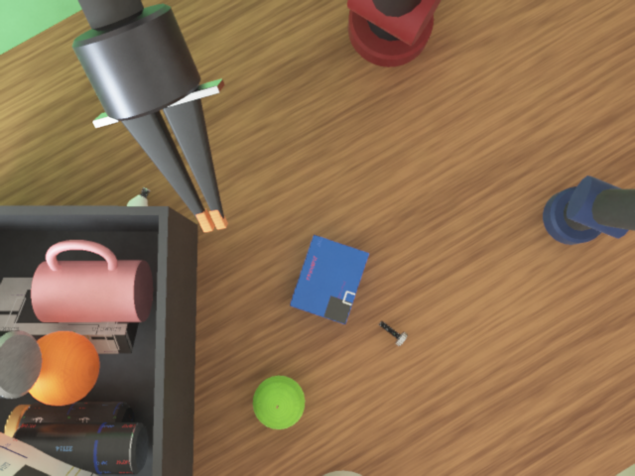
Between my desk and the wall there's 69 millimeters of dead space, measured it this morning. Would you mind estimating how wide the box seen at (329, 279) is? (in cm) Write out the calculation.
Depth ~ 79.6 cm
Endpoints: (302, 270), (356, 288)
Span in the image = sqrt((356 - 302)**2 + (288 - 270)**2) = 57 px
Focal length ~ 650 px
Real span = depth * span in the image / focal length = 79.6 * 57 / 650 = 7.0 cm
